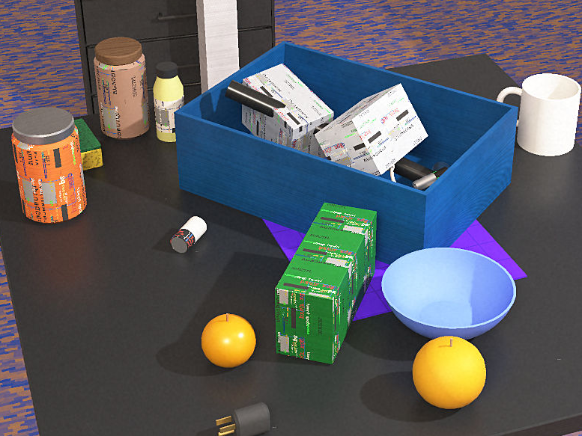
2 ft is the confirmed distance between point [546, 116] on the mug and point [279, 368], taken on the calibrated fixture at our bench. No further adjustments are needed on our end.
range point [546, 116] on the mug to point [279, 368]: 2 ft
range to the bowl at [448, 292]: 5 ft
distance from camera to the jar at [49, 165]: 5 ft
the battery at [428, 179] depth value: 5 ft
